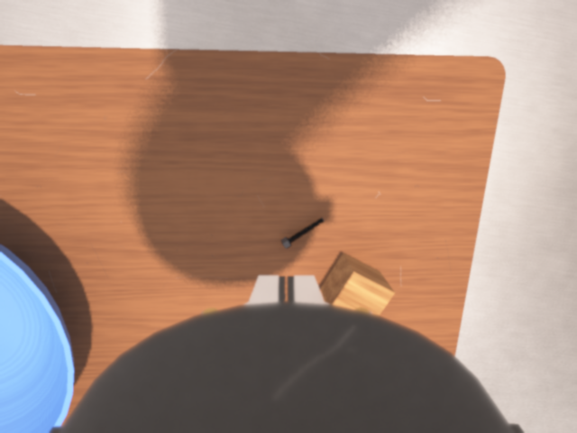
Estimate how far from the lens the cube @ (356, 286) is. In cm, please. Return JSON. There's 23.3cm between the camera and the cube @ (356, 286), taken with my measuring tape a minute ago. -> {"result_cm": 23.3}
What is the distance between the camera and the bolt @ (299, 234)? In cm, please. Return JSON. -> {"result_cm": 25.1}
